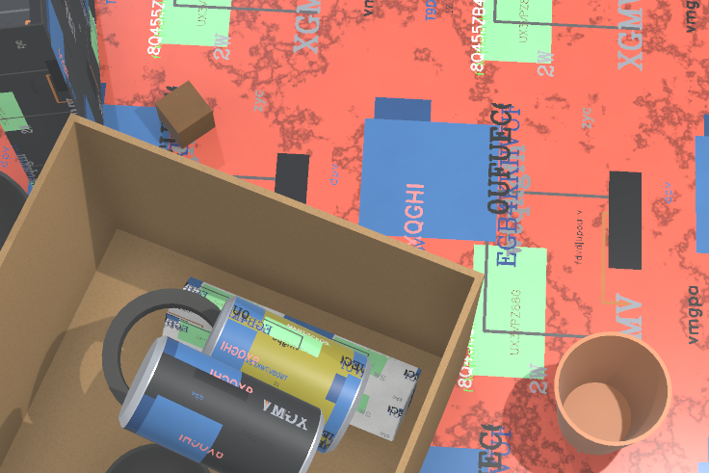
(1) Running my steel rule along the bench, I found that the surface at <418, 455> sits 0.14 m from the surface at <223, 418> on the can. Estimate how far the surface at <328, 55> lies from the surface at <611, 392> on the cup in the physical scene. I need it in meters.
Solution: 0.318
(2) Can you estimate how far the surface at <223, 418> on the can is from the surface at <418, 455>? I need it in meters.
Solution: 0.14
